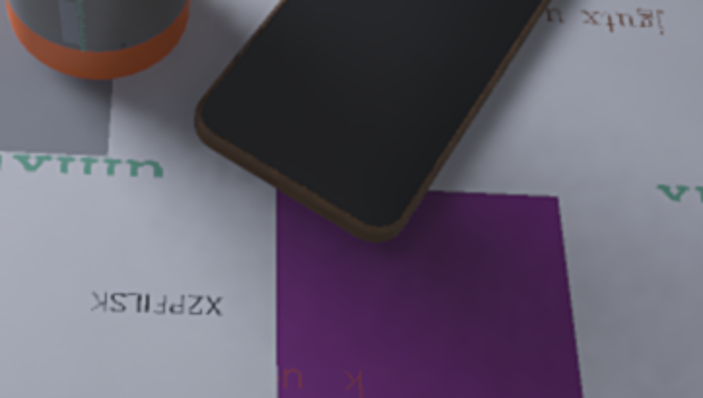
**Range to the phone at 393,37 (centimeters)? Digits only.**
36.3

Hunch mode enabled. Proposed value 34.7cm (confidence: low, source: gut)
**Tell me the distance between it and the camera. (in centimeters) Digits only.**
36.3

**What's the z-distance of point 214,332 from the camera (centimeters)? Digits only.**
31.4

